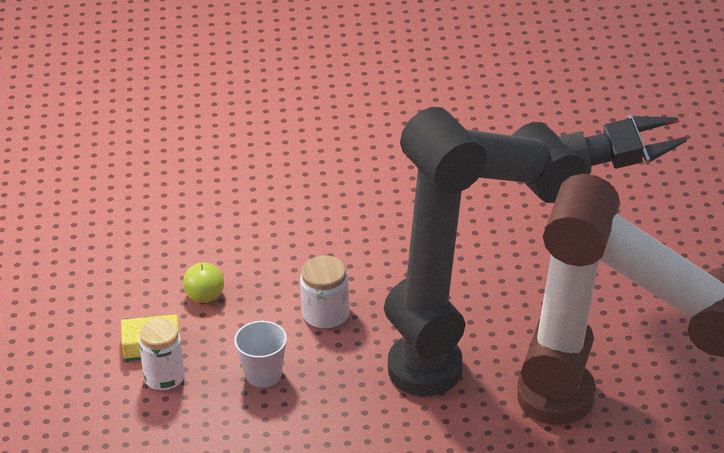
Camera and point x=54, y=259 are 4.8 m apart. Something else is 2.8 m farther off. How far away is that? 7.6 m
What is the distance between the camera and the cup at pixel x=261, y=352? approximately 4.5 m
